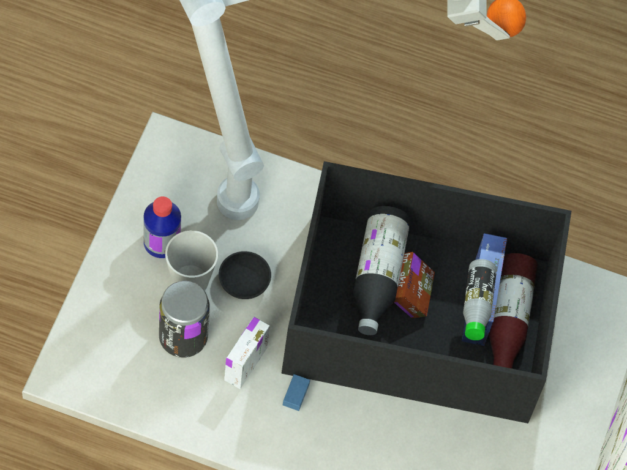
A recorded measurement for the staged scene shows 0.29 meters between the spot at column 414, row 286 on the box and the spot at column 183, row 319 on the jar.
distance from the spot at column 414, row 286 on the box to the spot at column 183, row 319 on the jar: 0.29 meters.
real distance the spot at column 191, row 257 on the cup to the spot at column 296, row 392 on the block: 0.21 meters.
